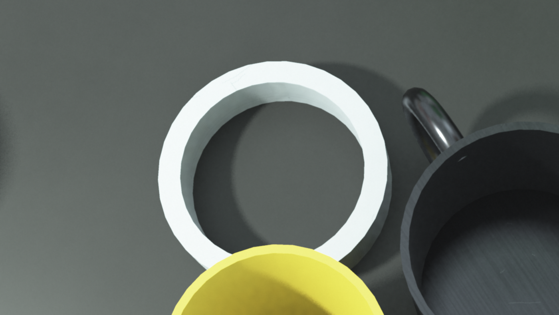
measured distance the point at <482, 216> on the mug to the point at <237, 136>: 11 cm
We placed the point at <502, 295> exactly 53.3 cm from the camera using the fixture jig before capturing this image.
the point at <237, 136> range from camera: 57.4 cm
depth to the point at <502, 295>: 53.3 cm
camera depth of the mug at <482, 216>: 54.4 cm
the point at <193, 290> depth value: 46.6 cm
